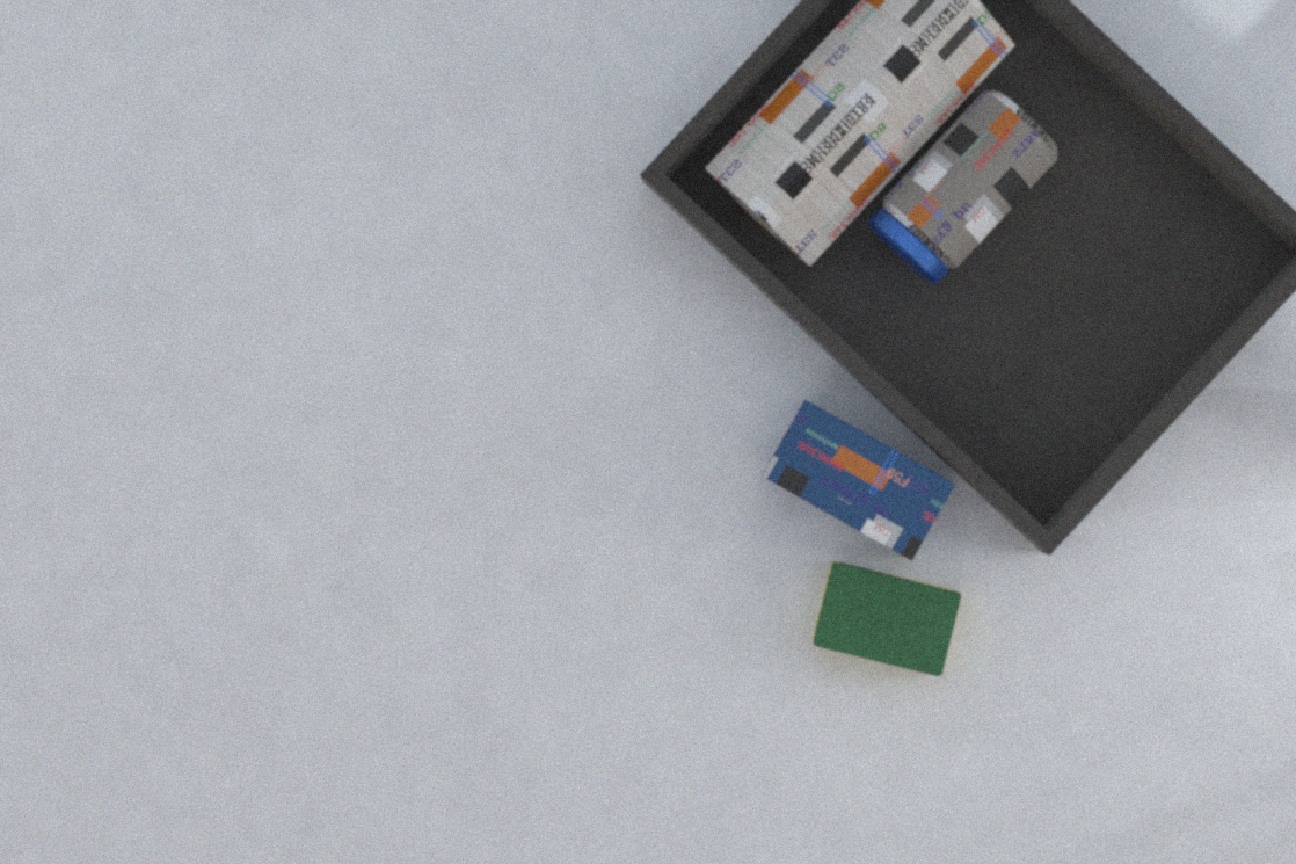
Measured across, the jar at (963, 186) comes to 7 cm.
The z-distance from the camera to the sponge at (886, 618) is 286 cm.
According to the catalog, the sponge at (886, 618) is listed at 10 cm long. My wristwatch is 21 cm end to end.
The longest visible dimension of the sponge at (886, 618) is 10 cm.
